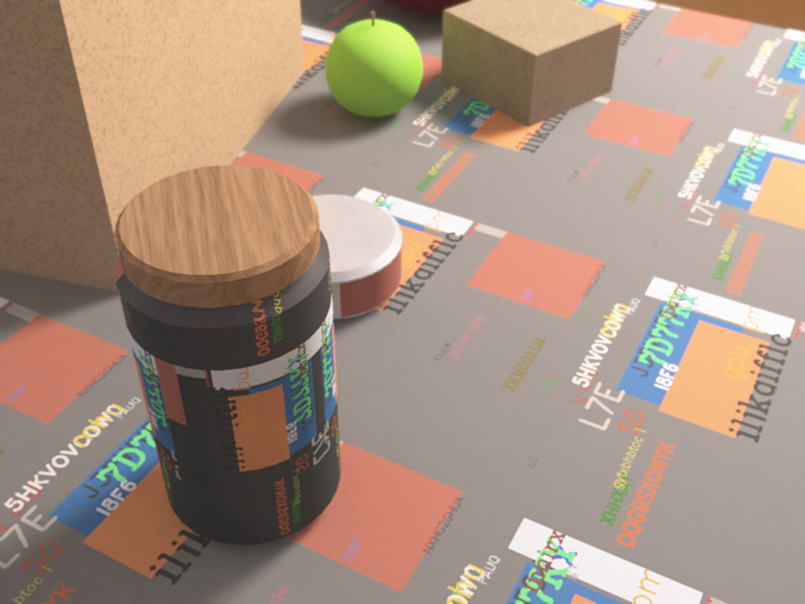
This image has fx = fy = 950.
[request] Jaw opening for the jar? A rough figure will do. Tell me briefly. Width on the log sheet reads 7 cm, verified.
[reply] 7 cm wide.
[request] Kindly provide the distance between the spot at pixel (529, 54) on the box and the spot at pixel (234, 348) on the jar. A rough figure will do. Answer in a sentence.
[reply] It comes to 37 cm.
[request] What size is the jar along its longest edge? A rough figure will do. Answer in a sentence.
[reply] It's 15 cm long.
